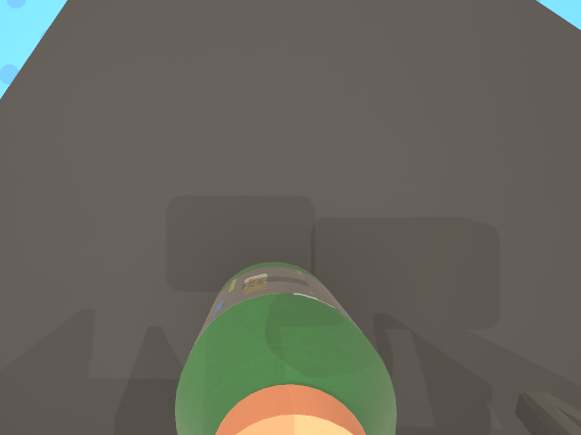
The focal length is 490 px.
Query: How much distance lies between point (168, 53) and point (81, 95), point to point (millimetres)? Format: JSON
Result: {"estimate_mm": 39}
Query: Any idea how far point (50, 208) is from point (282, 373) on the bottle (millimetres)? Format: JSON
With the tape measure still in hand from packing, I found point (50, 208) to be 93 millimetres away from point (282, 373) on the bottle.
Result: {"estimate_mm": 93}
